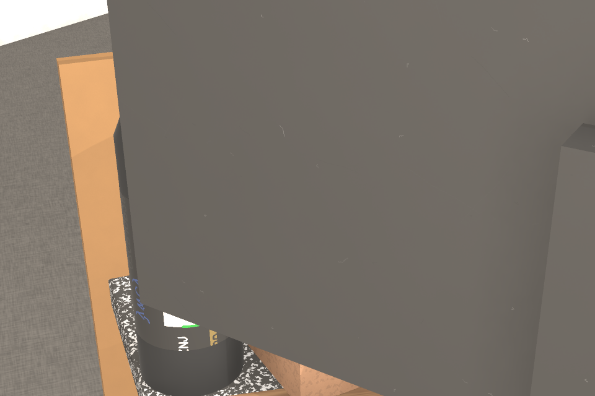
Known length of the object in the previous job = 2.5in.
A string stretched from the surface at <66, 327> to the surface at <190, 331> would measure 58.5in.
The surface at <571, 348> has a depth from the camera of 13.9in.
